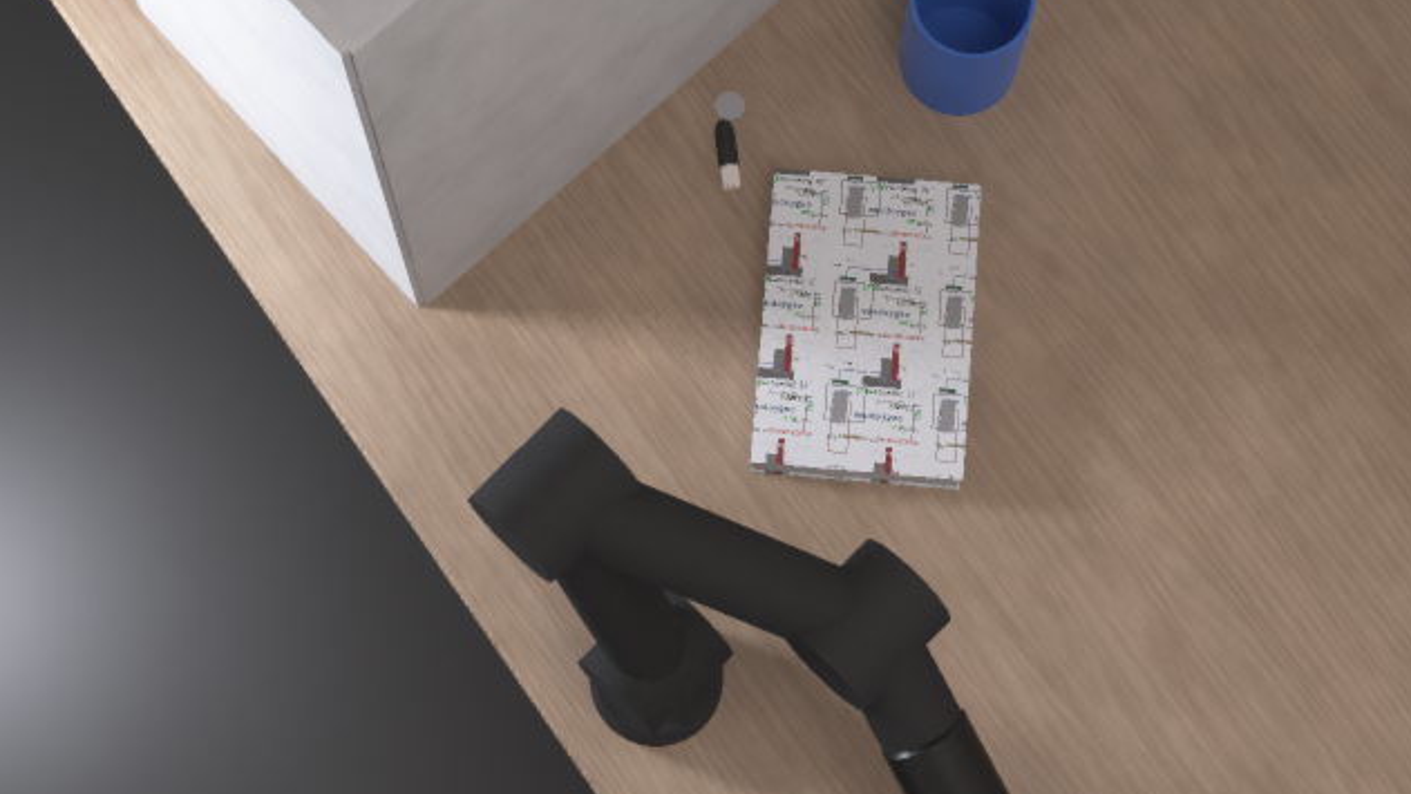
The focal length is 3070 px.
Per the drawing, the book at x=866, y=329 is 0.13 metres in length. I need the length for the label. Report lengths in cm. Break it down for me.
True size = 13.0 cm (your figure)
Answer: 13.0 cm
